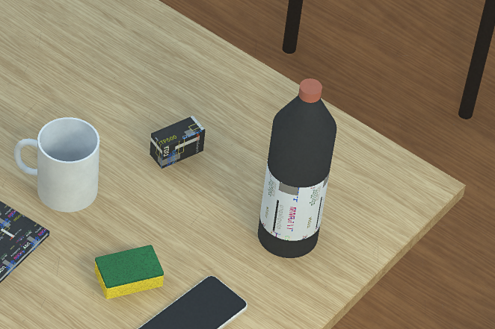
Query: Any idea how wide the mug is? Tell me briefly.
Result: roughly 0.11 meters
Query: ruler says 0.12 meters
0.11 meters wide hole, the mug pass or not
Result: No
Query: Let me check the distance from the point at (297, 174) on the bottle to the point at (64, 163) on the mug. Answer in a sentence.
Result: It comes to 0.38 meters.
